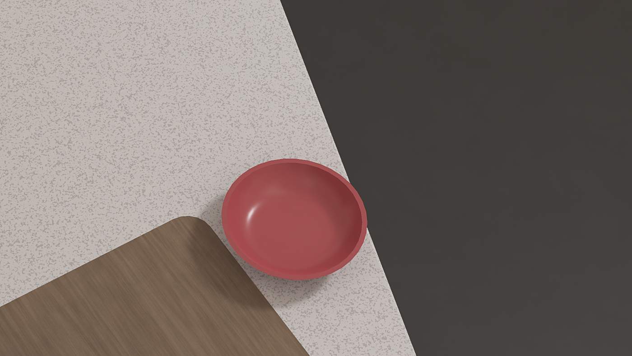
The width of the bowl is 0.084 meters.
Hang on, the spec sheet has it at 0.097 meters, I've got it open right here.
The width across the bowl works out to 0.097 meters.
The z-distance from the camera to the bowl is 1.104 meters.
